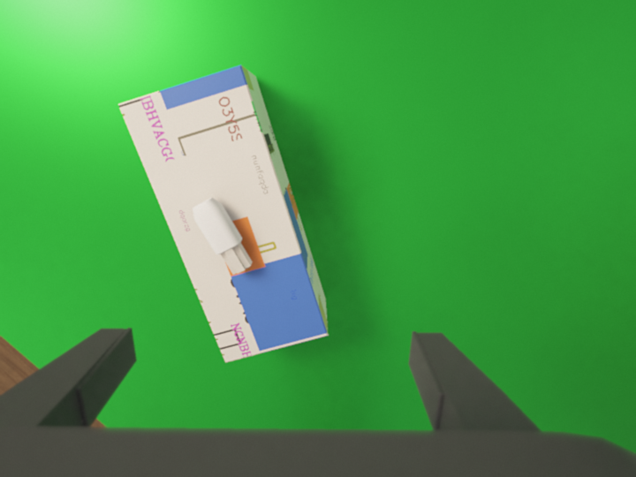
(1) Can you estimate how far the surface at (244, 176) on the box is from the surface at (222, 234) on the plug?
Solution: 3.5cm
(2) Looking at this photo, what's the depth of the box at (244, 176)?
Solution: 22cm
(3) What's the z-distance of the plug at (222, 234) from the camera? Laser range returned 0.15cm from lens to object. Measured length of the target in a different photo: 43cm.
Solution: About 21.5cm, going by the photo. Is 0.15cm a typo?
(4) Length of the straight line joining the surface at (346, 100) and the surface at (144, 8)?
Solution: 14cm
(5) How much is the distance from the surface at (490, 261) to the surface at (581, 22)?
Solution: 16.7cm
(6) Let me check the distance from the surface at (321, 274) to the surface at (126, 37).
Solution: 20.6cm
